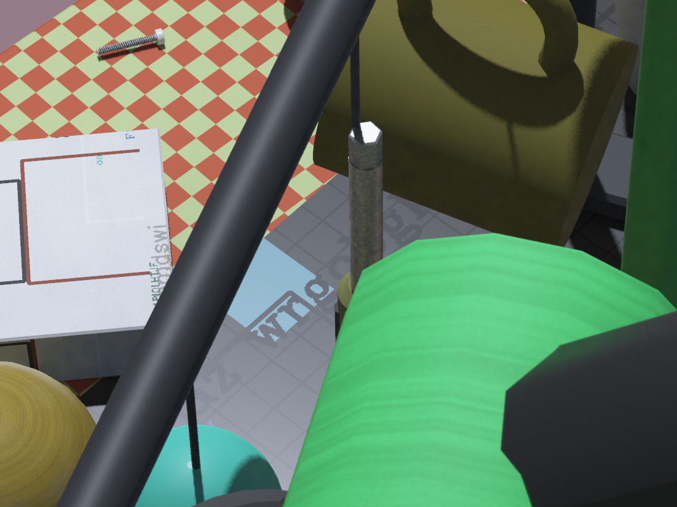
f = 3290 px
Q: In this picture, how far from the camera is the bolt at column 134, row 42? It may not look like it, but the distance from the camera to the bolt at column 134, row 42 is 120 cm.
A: According to the information above, 120 cm.
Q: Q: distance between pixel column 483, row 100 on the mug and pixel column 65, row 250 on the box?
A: 20.9 cm
